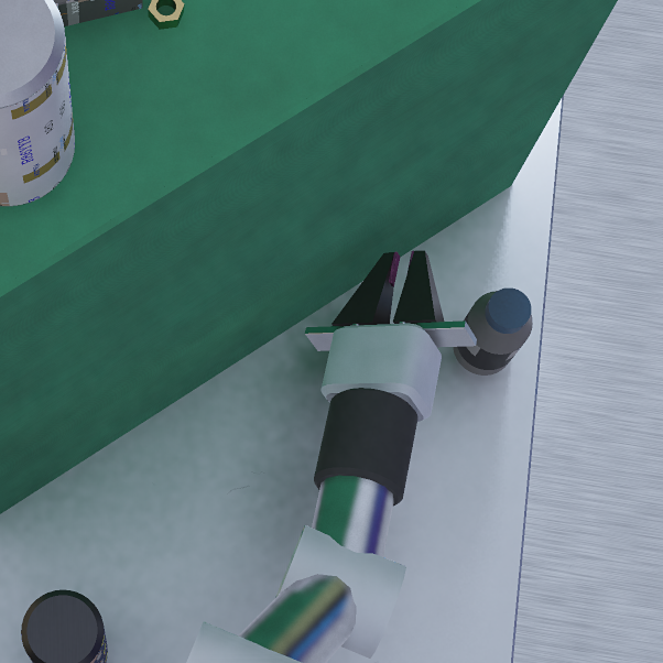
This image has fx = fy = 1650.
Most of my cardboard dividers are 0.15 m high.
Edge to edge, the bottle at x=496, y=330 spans 0.04 m.
